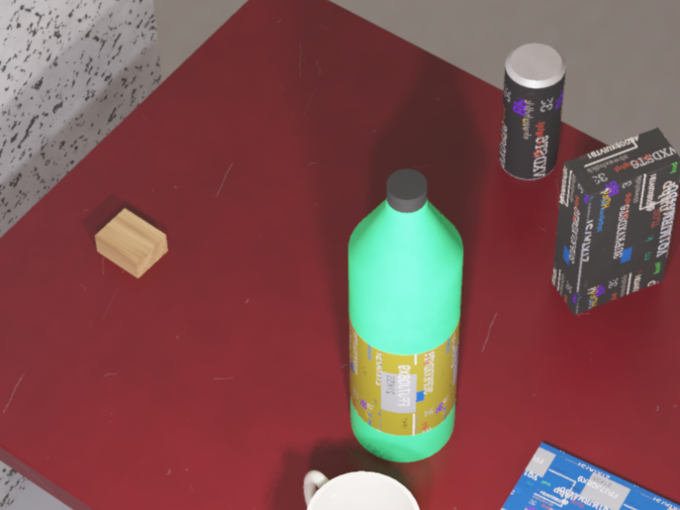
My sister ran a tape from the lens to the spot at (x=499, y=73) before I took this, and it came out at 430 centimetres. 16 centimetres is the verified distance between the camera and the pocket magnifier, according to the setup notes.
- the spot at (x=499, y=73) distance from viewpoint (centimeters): 430
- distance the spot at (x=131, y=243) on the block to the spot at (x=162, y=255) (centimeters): 5
